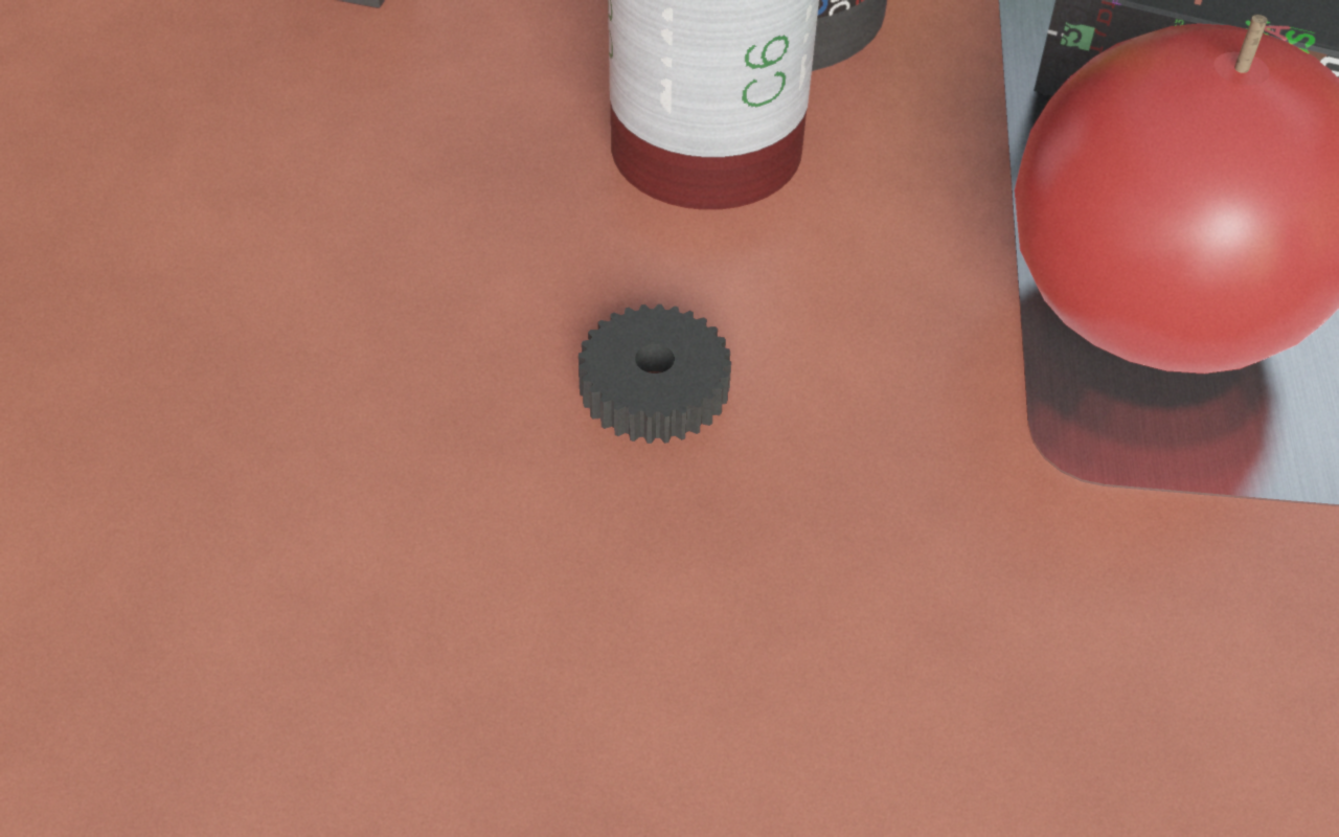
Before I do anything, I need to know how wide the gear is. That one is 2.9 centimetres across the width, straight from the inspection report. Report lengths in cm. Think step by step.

True size: about 2.9 cm (from the question)
Answer: 2.9 cm
